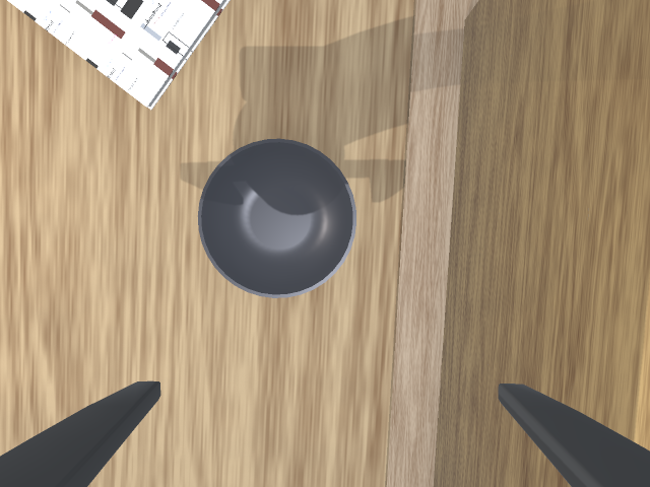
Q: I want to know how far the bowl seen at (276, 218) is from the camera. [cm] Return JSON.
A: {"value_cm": 41.7}
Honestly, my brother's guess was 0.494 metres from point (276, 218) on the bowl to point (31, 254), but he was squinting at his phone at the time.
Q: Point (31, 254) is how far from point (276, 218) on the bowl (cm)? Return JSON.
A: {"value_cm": 23.6}
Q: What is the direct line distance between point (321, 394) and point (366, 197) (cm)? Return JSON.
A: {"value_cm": 18.9}
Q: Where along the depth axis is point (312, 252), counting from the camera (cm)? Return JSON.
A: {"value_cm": 41.5}
